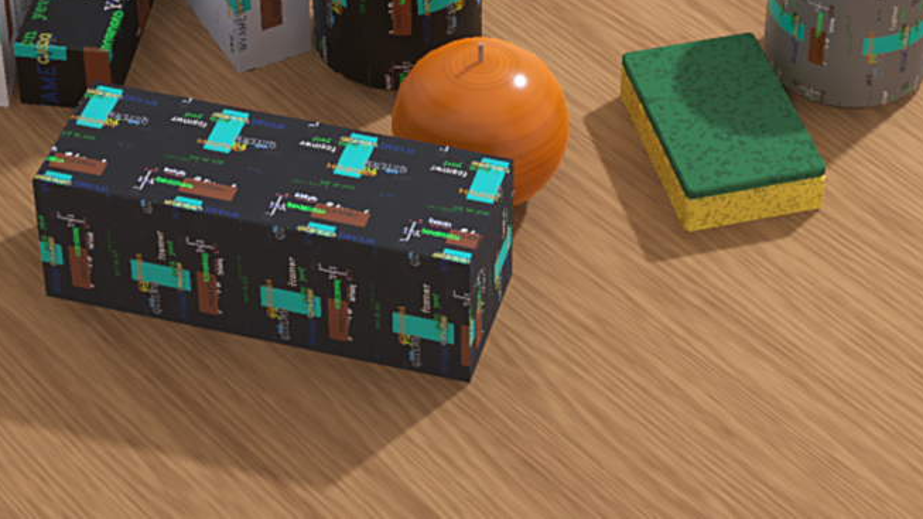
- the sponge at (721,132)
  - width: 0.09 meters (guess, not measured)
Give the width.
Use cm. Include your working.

Depth ≈ 129.2 cm
Endpoints: (653, 162), (787, 98)
Apparent span = √((787 - 653)² + (162 - 98)²) = 148 px
Focal length ≈ 2790 px
Actual span = depth · apparent span / focal length = 129.2 · 148 / 2790 = 6.9 cm
